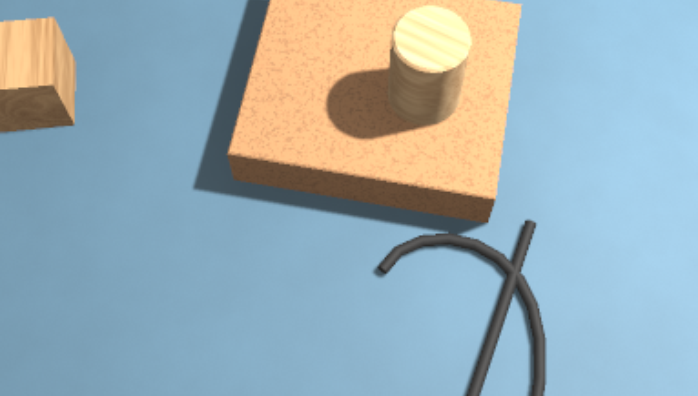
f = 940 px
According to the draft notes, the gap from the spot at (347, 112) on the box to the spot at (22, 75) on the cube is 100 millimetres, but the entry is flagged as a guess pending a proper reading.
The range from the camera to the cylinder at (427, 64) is 377 millimetres.
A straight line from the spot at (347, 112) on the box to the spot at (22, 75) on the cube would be 142 millimetres long.
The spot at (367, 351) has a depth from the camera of 402 millimetres.
